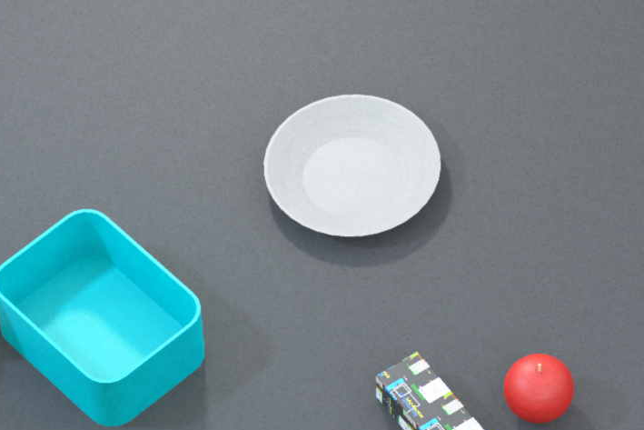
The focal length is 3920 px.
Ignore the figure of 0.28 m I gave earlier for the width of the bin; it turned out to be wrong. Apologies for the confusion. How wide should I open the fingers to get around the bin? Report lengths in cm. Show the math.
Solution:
Distance ~ 378.4 cm
Endpoints: (25, 247), (174, 385)
Apparent span = sqrt((174 - 25)**2 + (385 - 247)**2) = 203 px
Real span = distance * apparent span / focal length = 378.4 * 203 / 3920 = 19.6 cm
